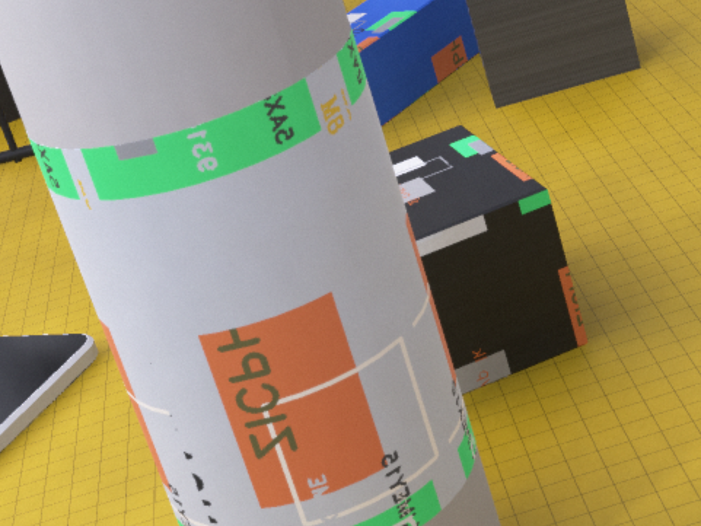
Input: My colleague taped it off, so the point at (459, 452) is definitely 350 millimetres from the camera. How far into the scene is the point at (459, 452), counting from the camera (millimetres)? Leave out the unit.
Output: 350
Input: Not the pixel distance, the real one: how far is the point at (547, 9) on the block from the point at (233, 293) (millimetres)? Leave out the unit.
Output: 348
